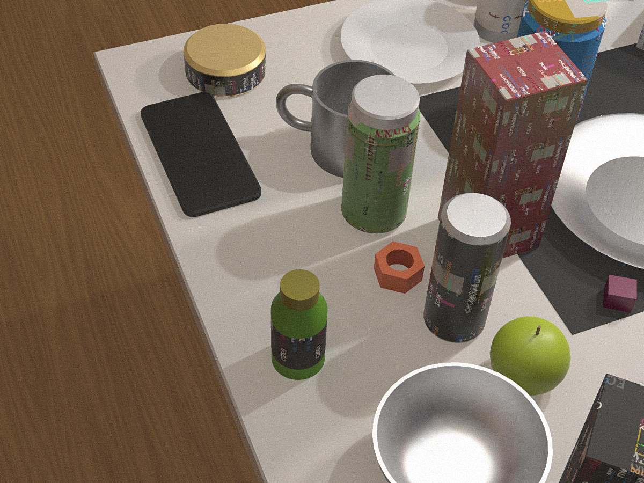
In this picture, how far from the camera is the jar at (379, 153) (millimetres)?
849 mm from the camera.

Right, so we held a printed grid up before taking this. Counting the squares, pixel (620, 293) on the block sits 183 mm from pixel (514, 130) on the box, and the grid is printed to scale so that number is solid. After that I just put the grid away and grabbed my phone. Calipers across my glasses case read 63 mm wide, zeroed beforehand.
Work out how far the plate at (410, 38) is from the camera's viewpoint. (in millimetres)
The camera is 1093 mm from the plate at (410, 38).

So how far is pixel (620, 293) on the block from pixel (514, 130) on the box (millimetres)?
The answer is 183 mm.

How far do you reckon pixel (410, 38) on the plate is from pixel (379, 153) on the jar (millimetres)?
304 mm

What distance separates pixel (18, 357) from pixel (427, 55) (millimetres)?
I get 916 mm.

